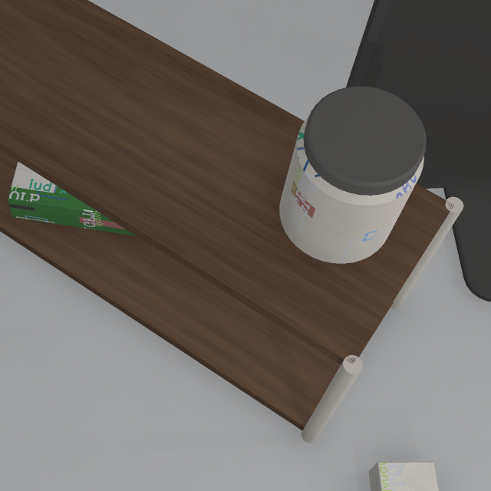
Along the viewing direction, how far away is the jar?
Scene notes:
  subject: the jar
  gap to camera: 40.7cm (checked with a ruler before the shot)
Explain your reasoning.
Depth ~ 40.7 cm (from the question)
No estimate is needed, so the answer is 40.7 cm.
